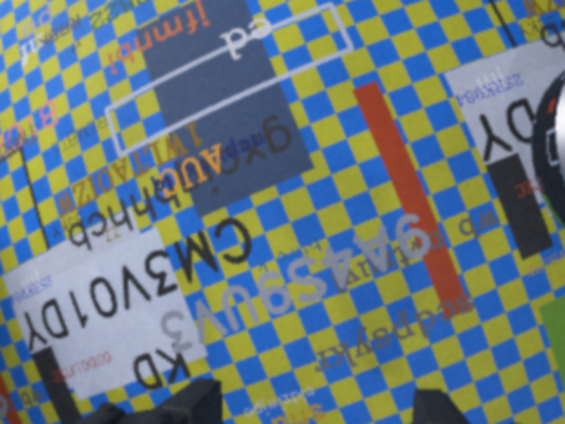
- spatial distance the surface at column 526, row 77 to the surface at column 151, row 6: 16.8 centimeters.
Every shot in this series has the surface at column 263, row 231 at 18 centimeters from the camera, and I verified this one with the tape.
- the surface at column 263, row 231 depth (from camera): 18 centimeters.
